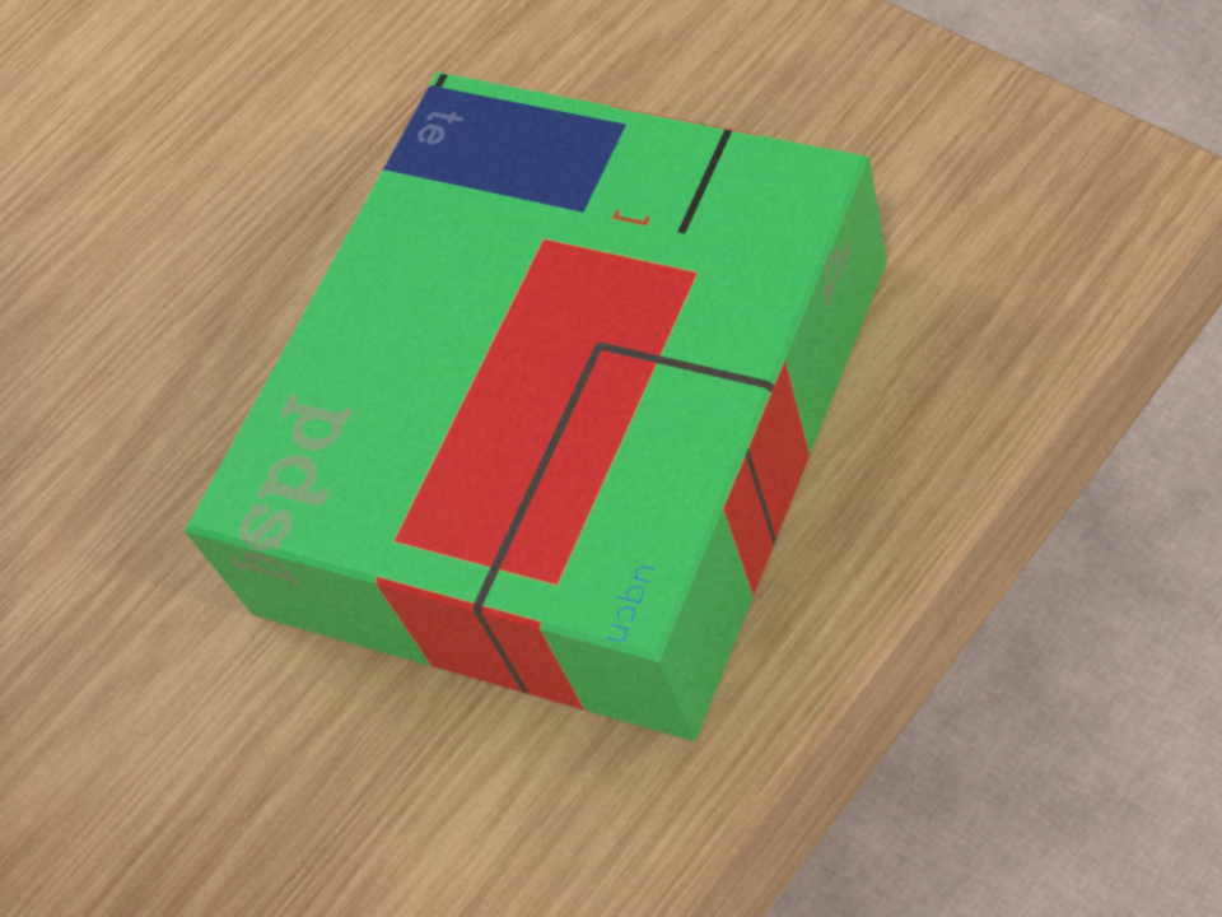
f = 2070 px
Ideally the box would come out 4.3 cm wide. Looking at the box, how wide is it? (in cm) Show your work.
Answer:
Distance from the camera ≈ 30.7 cm
Edges: (317, 288), (798, 481)
Size in pixels = √((798 - 317)² + (481 - 288)²) = 518 px
True size = distance from the camera · size in pixels / focal length = 30.7 · 518 / 2070 = 7.7 cm
